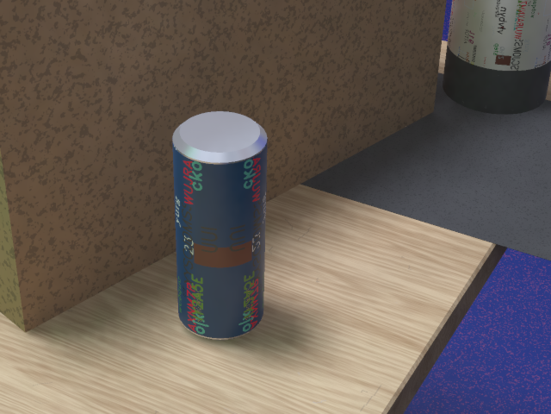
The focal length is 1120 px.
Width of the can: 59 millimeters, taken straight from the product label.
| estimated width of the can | 59 millimeters. |
